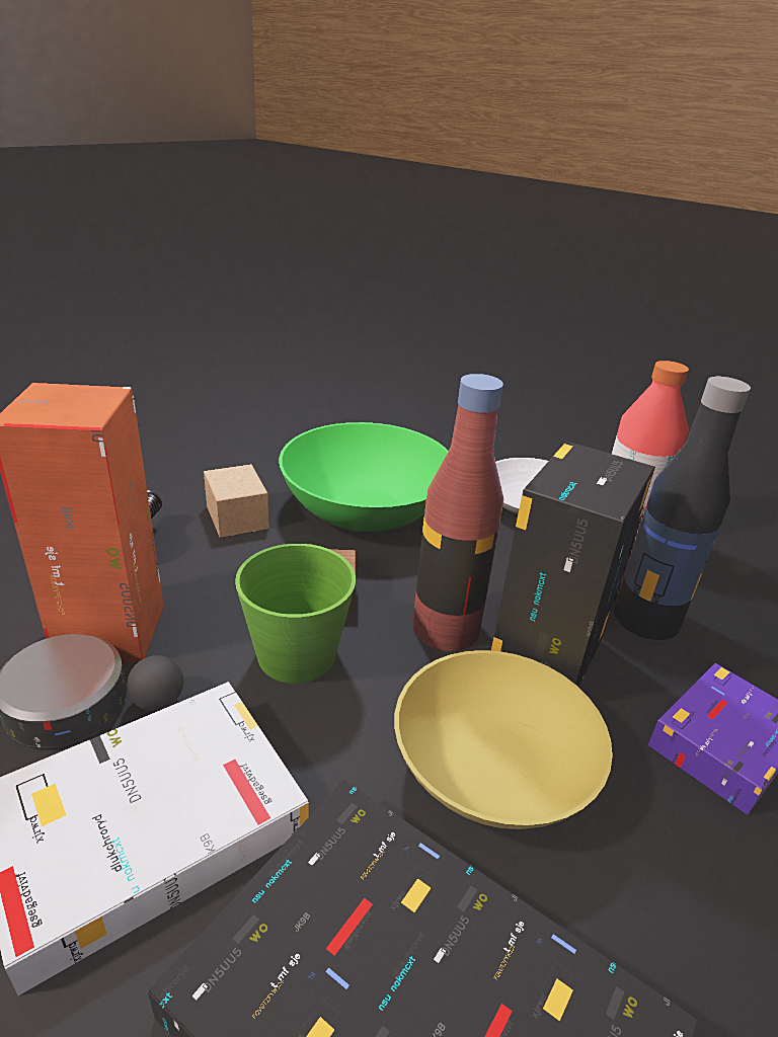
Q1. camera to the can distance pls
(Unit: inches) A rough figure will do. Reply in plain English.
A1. Roughly 19 inches.

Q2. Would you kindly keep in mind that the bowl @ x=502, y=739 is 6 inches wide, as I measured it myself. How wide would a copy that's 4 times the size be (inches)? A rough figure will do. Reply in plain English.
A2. It works out to 24 inches.

